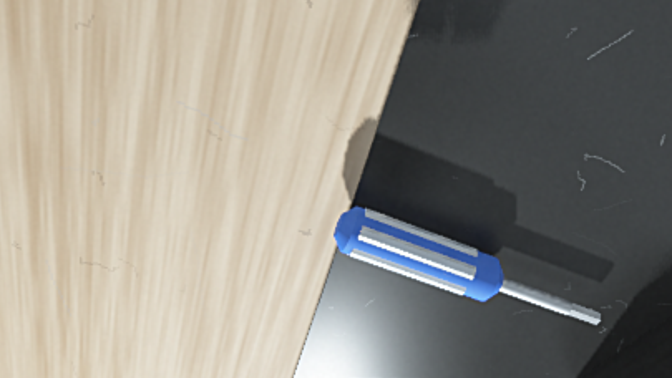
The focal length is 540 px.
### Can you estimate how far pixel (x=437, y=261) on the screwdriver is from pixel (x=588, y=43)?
Straight line: 62 mm.

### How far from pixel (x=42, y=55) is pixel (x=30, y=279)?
Close to 75 mm.

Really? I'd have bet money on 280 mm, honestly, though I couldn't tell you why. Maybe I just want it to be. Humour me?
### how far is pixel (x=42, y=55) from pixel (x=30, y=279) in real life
Around 75 mm.

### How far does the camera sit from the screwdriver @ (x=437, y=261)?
Its depth is about 135 mm.

